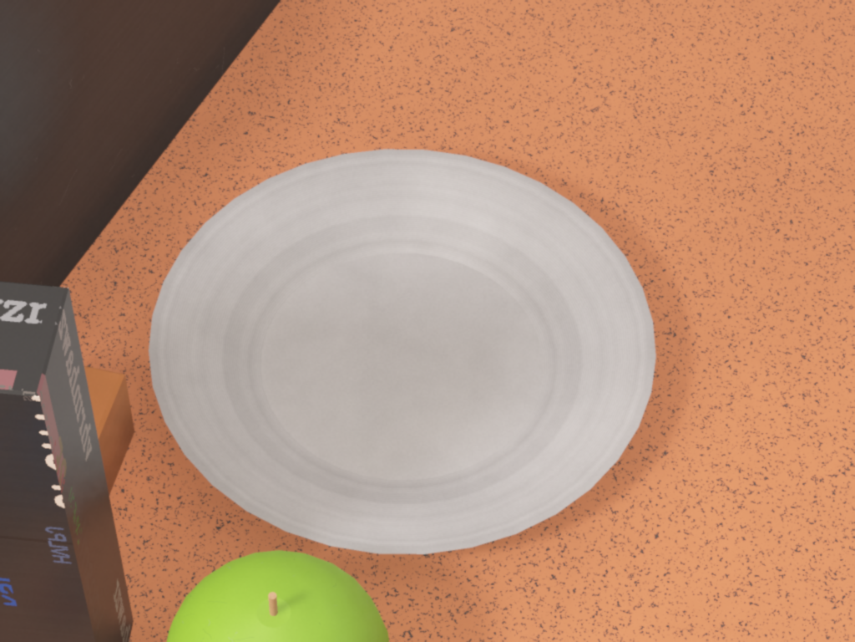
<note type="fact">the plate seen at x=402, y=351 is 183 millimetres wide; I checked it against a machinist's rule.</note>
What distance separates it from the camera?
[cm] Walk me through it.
Actual span: about 18.3 cm (from the question)
Edges: (149, 351), (655, 351)
Span in the image = 655 - 149 = 506 px
Focal length: about 2010 px
Depth = focal length * actual span / span in the image = 2010 * 18.3 / 506 = 72.7 cm
